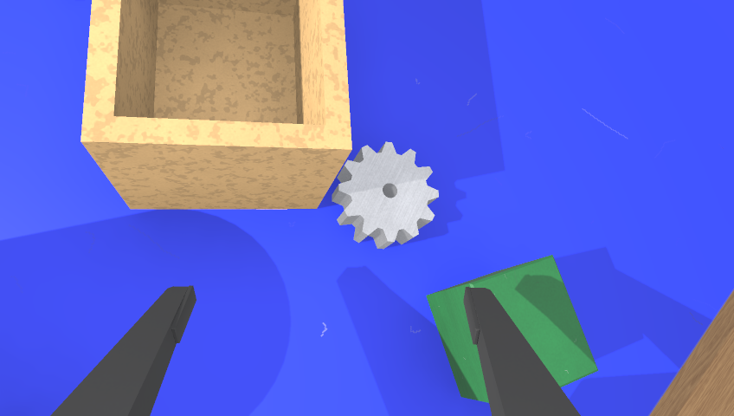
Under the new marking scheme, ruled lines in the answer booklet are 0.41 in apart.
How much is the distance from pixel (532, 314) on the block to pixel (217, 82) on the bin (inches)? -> My estimate is 6 in.
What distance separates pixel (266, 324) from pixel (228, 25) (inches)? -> About 5 in.
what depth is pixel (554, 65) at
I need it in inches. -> Its depth is about 11 in.
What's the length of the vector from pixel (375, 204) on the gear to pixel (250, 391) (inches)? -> roughly 3 in
